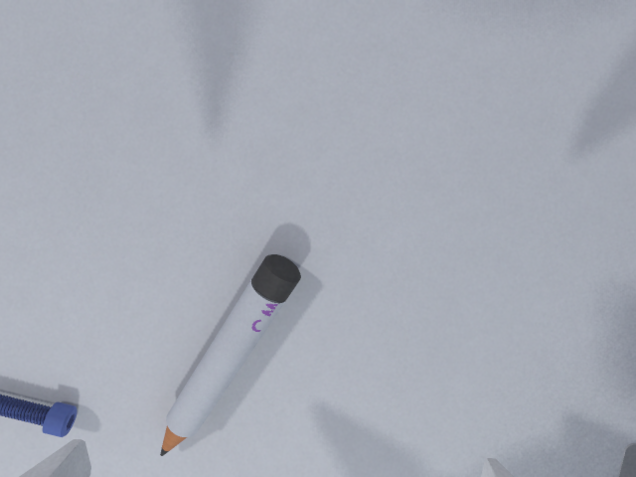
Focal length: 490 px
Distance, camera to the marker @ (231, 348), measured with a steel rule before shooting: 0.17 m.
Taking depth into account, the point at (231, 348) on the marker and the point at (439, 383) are 0.082 m apart.
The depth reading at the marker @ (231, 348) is 0.17 m.
